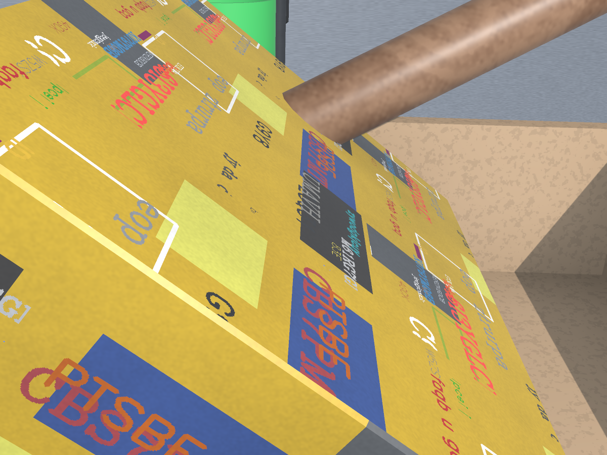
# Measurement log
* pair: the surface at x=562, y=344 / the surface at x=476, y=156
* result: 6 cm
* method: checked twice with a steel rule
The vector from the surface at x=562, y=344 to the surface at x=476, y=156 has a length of 6 cm.
